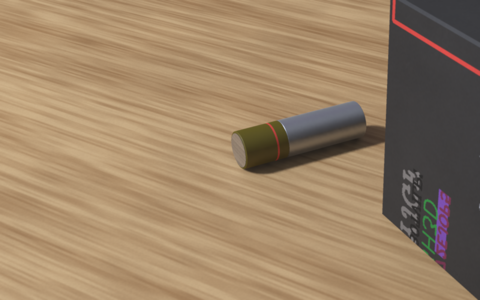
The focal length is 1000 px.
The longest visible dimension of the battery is 52 mm.
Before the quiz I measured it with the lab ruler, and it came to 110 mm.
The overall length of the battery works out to 110 mm.
